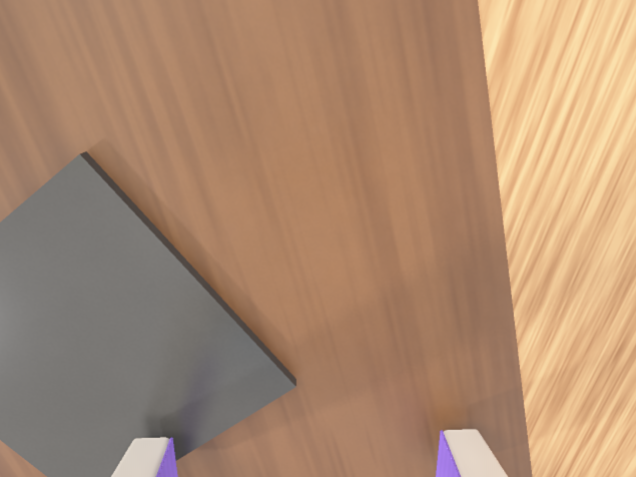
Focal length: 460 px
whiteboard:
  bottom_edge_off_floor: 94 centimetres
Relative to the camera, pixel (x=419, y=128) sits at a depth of 9.9 centimetres.
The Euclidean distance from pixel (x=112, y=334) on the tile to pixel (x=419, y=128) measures 8.7 centimetres.
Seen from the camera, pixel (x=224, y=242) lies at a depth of 10.8 centimetres.
